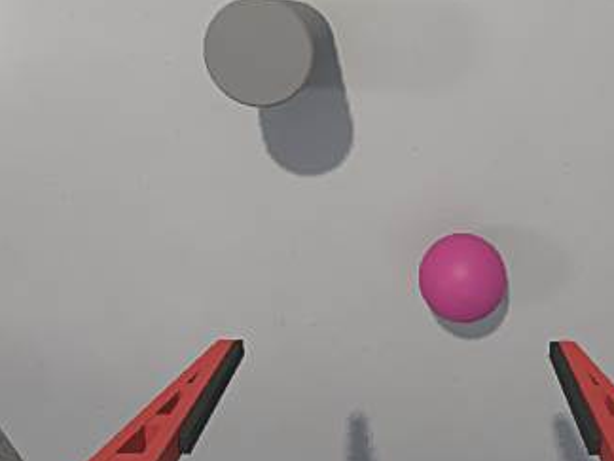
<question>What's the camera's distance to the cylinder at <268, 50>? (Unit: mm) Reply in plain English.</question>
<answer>226 mm from the camera.</answer>
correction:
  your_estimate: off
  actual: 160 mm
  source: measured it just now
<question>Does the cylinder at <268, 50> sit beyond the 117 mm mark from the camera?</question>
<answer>Yes</answer>
